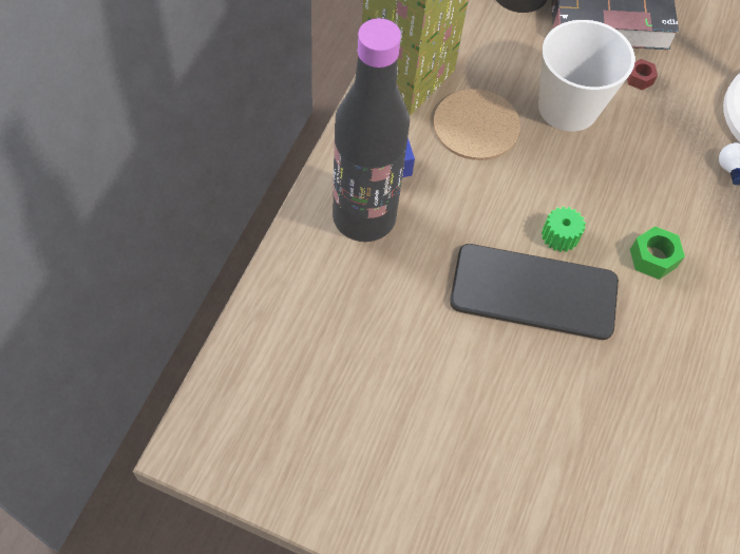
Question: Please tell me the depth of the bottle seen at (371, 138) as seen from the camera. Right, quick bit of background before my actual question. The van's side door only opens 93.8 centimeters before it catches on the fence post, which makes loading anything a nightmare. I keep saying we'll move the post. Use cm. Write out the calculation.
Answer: Real size: about 5.7 cm
Edge pixels: (334, 129), (407, 131)
Size in the image = sqrt((407 - 334)^2 + (131 - 129)^2) = 73 px
Focal length: about 900 px
Distance from the camera = focal length * real size / size in the image = 900 * 5.7 / 73 = 70.3 cm
